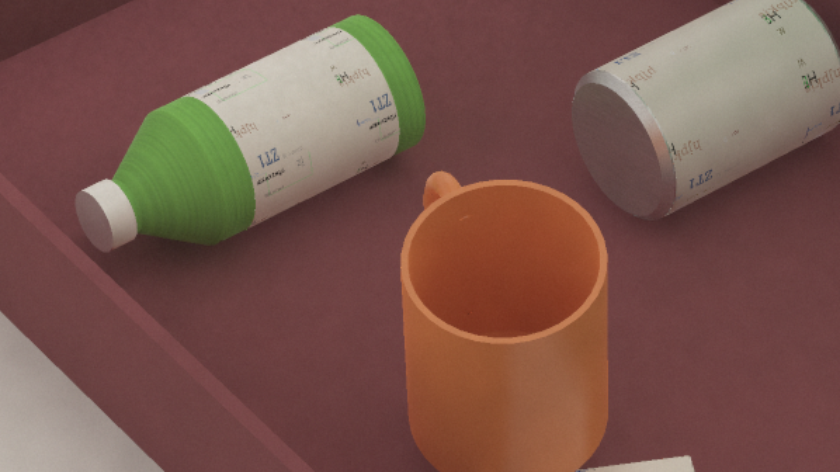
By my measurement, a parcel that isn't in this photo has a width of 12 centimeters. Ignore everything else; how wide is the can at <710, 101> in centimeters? 7 centimeters
